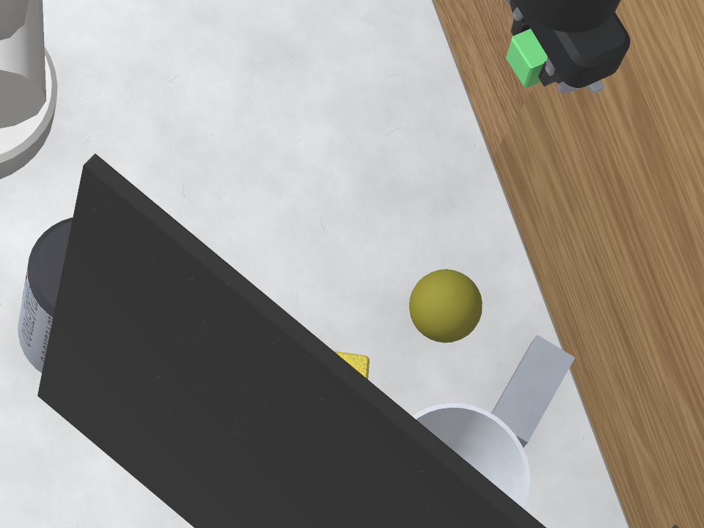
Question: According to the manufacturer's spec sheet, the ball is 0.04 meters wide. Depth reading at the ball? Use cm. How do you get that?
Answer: Actual size = 4.0 cm, as given
Edge pixels: (409, 305), (482, 305)
Size in pixels = 482 - 409 = 73 px
Focal length ≈ 2290 px
Distance = focal length * actual size / size in pixels = 2290 * 4.0 / 73 = 125.5 cm
